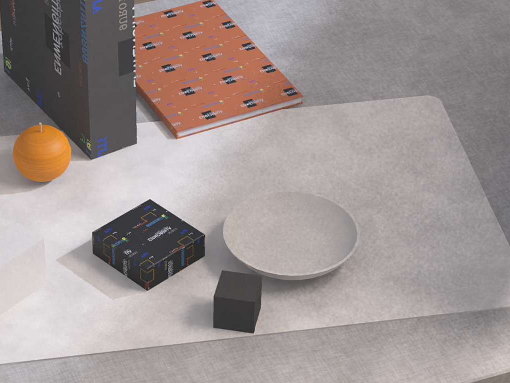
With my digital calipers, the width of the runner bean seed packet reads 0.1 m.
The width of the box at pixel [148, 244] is 0.08 m.
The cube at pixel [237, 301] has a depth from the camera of 1.83 m.
